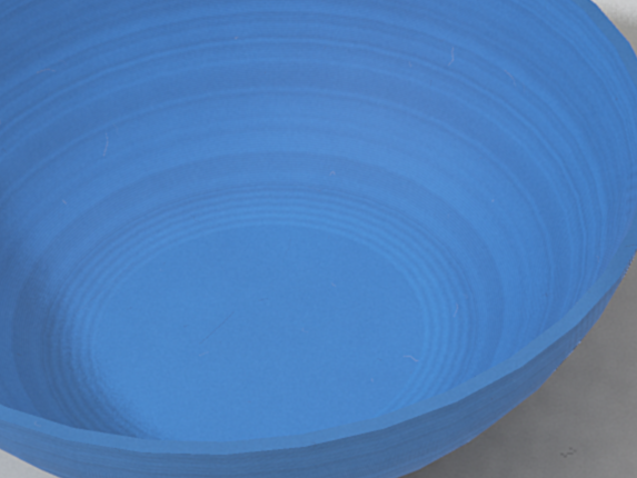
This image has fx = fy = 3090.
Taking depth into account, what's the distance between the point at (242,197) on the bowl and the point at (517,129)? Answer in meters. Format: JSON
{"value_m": 0.06}
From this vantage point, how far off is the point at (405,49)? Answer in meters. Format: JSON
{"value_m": 0.63}
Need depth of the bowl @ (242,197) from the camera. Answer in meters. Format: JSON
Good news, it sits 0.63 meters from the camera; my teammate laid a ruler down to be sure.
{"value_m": 0.63}
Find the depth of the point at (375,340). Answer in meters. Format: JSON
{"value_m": 0.6}
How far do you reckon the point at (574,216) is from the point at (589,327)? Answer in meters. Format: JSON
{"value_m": 0.05}
